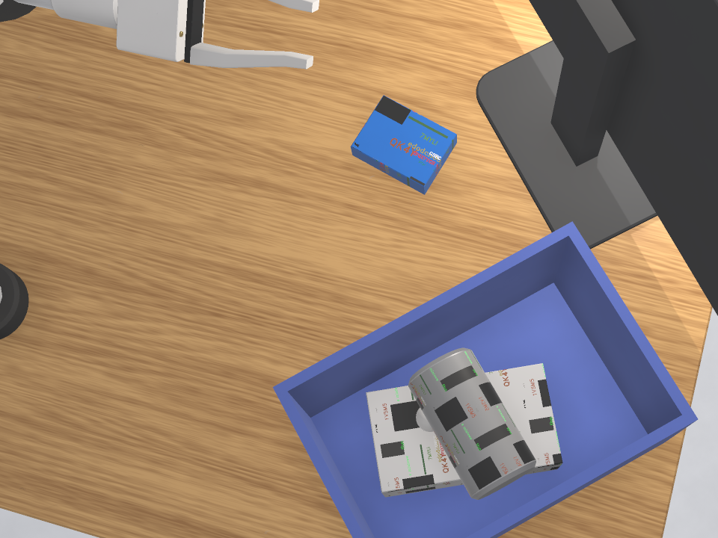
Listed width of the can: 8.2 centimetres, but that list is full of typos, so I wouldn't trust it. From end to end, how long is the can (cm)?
12.3 centimetres
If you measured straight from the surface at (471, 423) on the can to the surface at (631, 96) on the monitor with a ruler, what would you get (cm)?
32 centimetres
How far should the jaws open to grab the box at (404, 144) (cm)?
9.2 centimetres
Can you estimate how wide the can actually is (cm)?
6.4 centimetres
